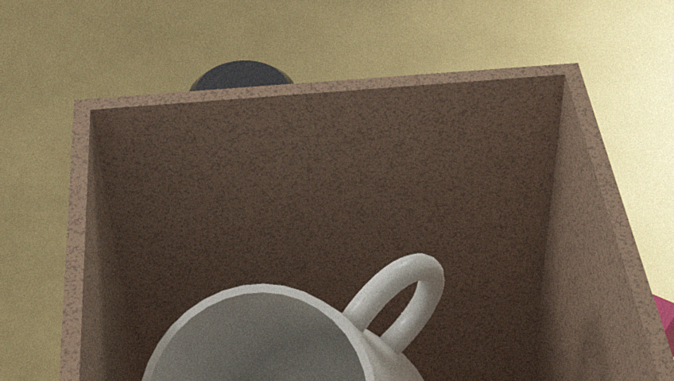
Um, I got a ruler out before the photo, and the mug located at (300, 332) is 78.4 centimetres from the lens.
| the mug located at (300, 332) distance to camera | 78.4 centimetres |
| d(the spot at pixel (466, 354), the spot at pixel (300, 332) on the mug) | 17.2 centimetres |
